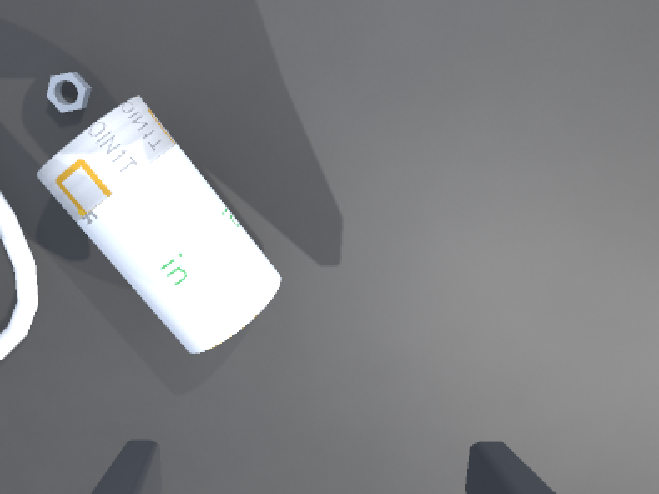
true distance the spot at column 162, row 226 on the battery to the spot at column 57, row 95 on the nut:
5 cm
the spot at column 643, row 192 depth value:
18 cm
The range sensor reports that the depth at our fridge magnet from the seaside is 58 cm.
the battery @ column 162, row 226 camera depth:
14 cm
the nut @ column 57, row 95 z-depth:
16 cm
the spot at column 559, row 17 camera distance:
17 cm
